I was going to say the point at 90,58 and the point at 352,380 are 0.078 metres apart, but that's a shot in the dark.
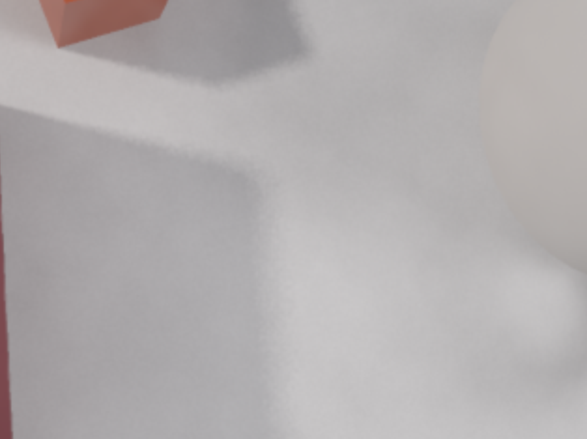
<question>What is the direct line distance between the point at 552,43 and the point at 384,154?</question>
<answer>Somewhere around 0.05 metres.</answer>
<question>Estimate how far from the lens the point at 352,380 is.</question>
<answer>The depth is 0.241 metres.</answer>
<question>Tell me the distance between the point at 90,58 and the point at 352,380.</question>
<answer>Looks like 0.096 metres.</answer>
